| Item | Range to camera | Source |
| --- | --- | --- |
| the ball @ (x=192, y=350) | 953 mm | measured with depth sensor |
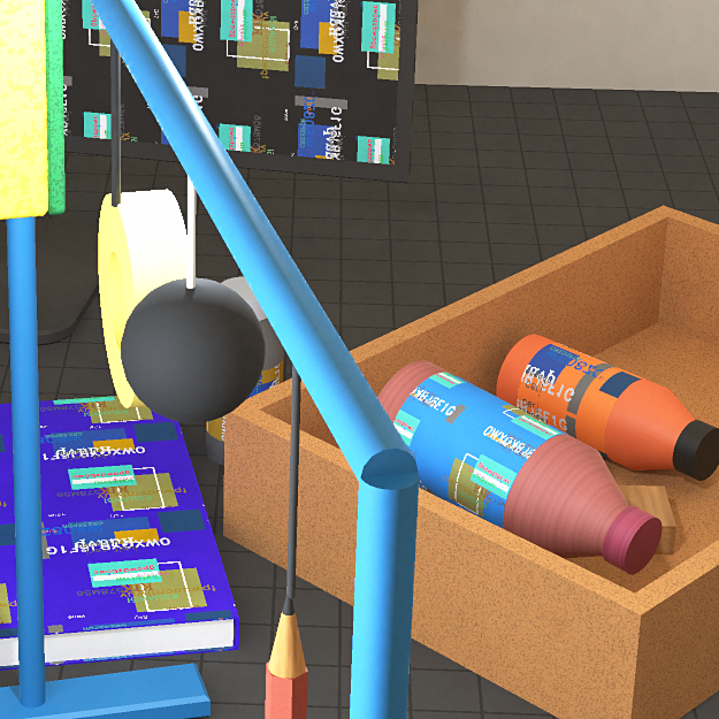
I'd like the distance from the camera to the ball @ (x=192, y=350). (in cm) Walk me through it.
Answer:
Distance from the camera = 95.3 cm (given)
Answer: 95.3 cm
